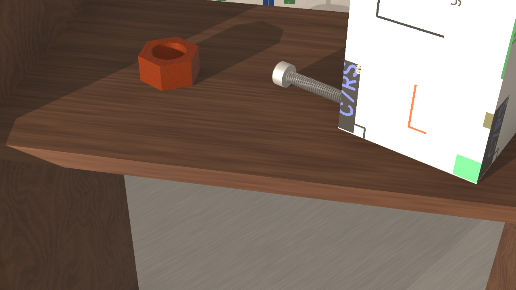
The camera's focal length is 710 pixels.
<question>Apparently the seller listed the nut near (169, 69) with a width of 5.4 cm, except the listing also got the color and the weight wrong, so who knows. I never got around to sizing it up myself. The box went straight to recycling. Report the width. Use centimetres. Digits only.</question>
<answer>2.8</answer>
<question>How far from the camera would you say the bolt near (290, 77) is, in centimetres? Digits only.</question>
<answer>32.9</answer>
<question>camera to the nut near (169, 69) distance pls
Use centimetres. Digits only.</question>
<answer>32.5</answer>
